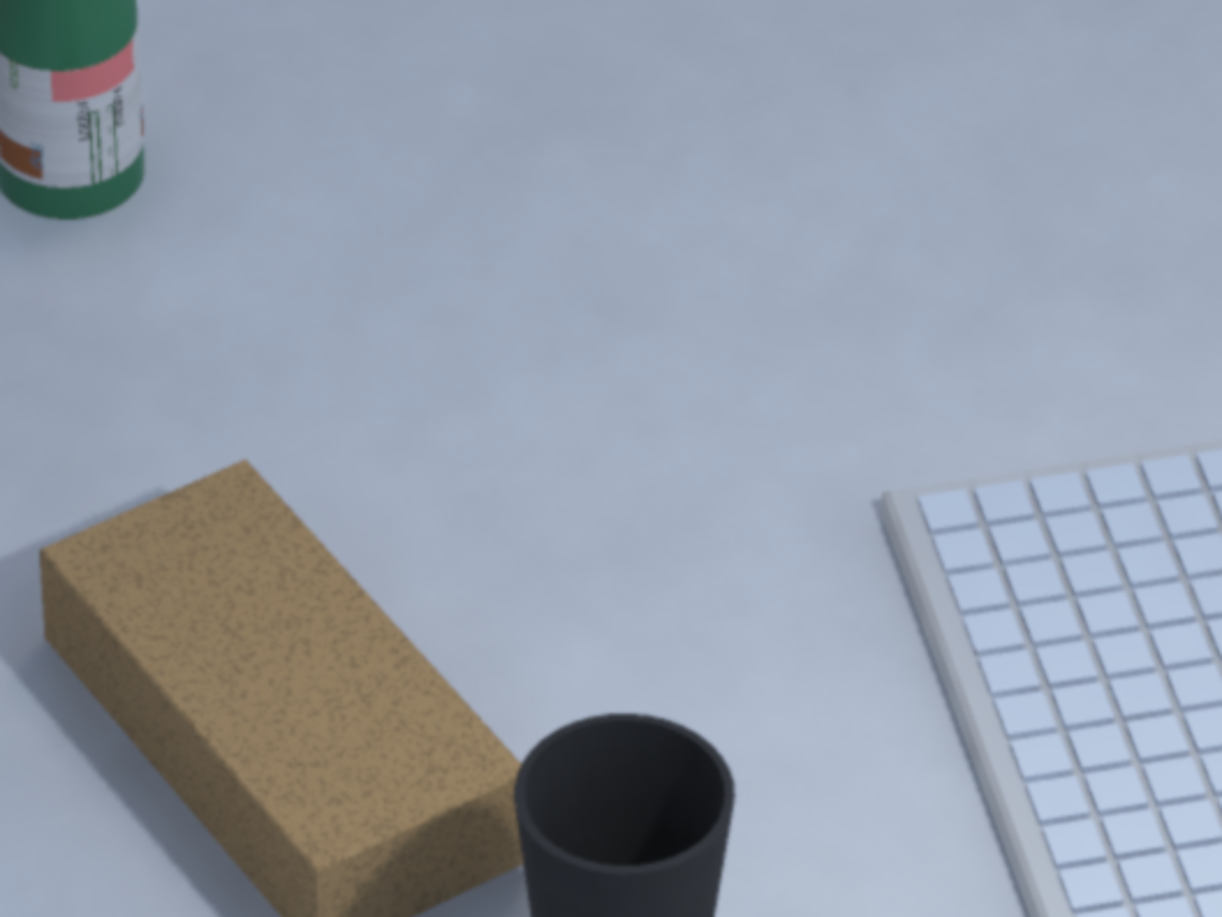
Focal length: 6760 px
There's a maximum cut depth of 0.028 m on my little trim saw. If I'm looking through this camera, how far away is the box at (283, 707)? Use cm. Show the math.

Real span ≈ 8.5 cm
Endpoints: (179, 793), (387, 616)
Span in pixels = √((387 − 179)² + (793 − 616)²) = 273 px
Depth = focal length × real span / span in pixels = 6760 × 8.5 / 273 = 210.5 cm
